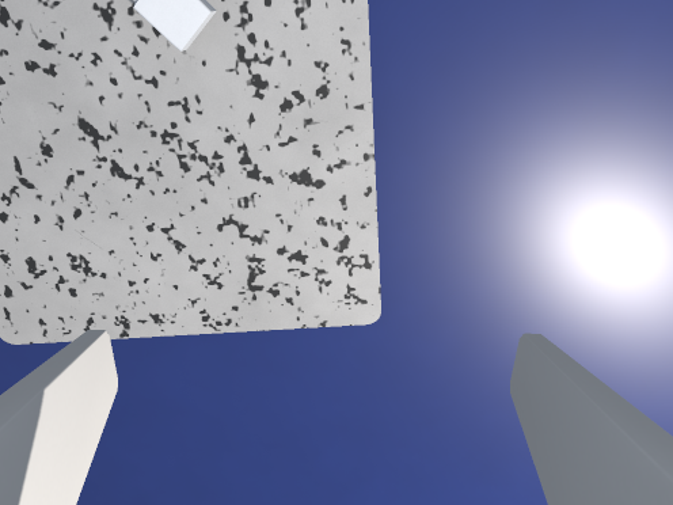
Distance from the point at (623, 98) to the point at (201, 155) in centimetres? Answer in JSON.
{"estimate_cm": 23.7}
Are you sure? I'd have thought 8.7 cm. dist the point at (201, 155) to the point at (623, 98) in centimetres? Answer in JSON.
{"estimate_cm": 23.7}
